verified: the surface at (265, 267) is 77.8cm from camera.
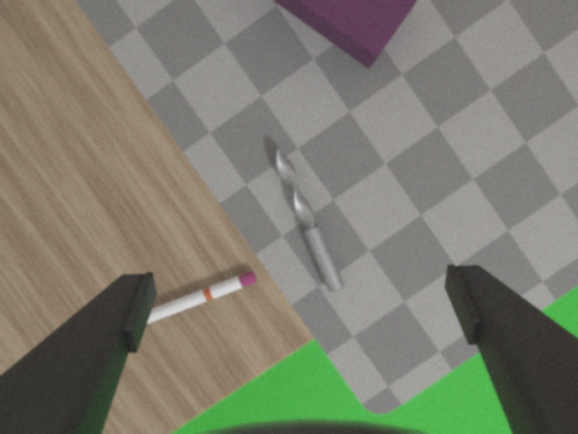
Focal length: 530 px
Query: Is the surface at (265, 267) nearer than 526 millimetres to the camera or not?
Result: No.
